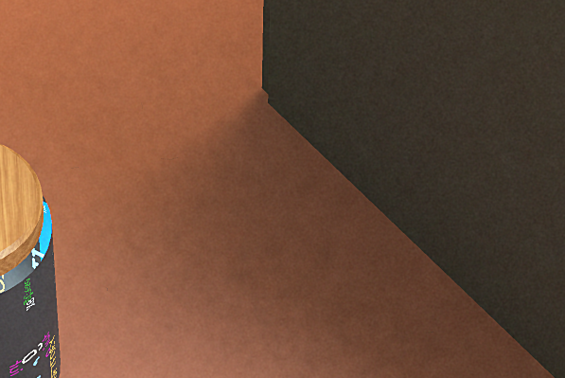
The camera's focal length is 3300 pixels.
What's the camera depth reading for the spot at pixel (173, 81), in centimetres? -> 158 centimeters.
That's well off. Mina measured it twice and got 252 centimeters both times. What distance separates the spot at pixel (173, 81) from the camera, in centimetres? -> 252 centimeters.
